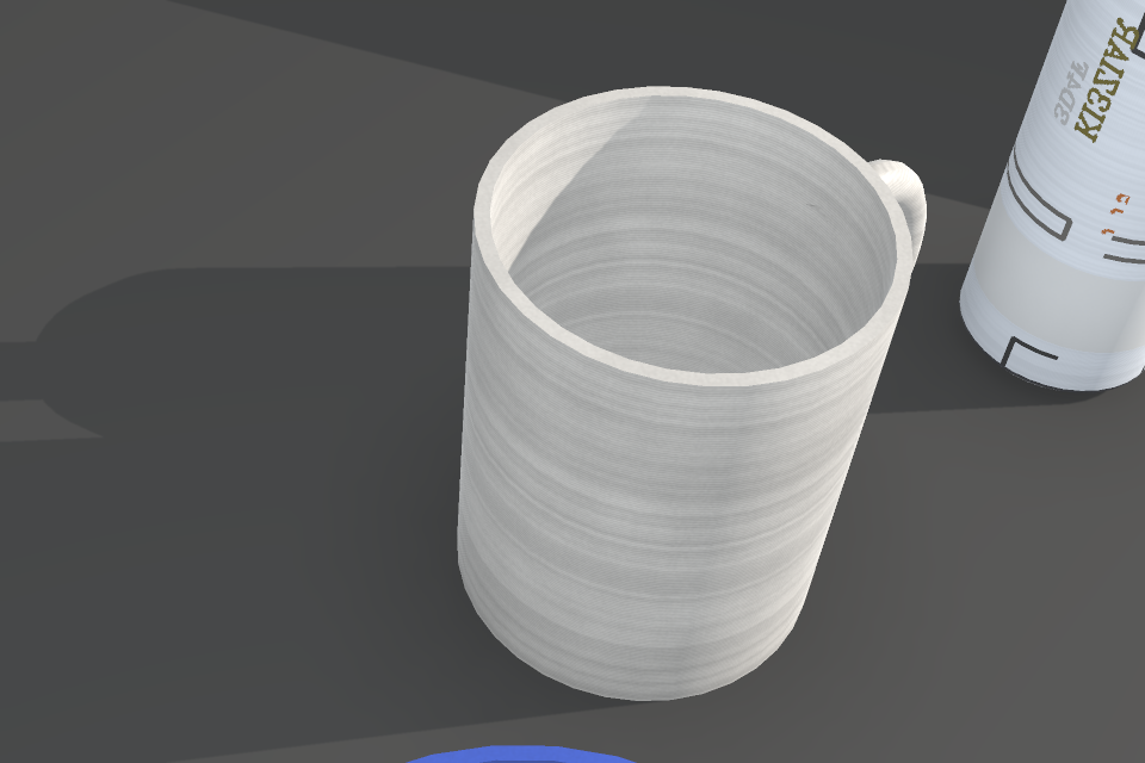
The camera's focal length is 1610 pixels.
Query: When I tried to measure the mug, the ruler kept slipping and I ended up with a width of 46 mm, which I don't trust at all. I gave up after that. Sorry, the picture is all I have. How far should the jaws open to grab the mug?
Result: Around 79 mm.
